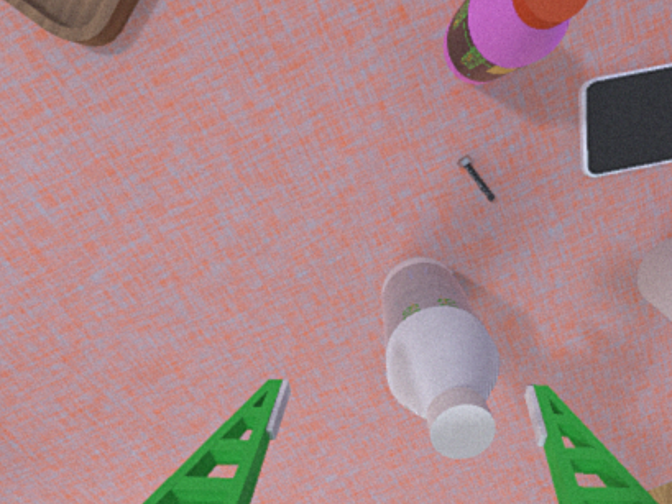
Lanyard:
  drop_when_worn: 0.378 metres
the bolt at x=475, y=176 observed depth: 0.296 metres
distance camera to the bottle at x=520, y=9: 0.167 metres
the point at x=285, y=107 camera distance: 0.304 metres
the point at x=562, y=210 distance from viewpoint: 0.303 metres
